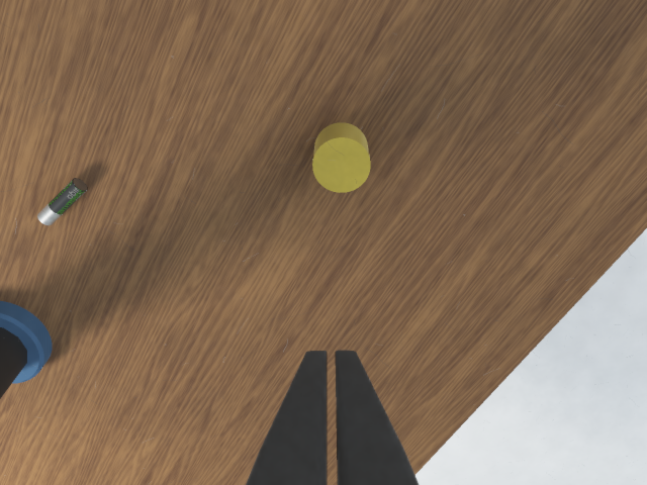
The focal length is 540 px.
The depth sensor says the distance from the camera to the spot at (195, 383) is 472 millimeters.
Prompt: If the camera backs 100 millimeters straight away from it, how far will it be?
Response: 572 millimeters

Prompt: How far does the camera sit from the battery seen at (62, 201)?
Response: 380 millimeters

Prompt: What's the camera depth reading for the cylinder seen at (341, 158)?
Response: 338 millimeters

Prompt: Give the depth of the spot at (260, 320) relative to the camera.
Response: 439 millimeters

